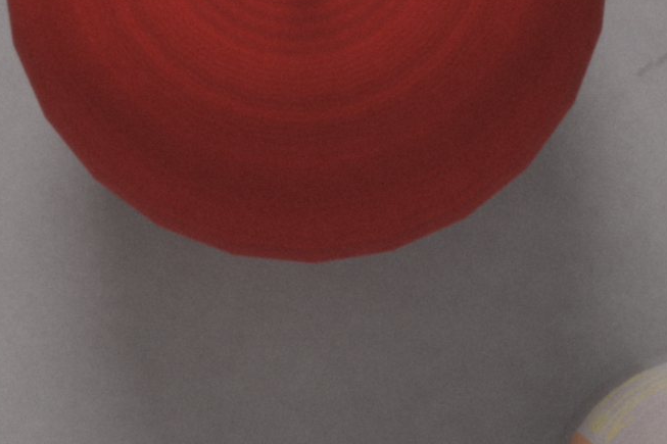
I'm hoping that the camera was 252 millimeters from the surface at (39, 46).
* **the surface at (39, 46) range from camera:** 238 millimeters.
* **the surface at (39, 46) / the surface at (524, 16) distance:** 60 millimeters.
